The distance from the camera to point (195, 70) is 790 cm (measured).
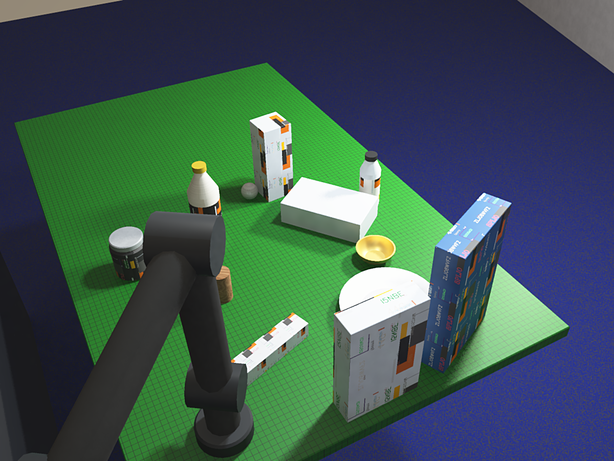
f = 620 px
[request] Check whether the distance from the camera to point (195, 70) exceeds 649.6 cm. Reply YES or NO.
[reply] YES
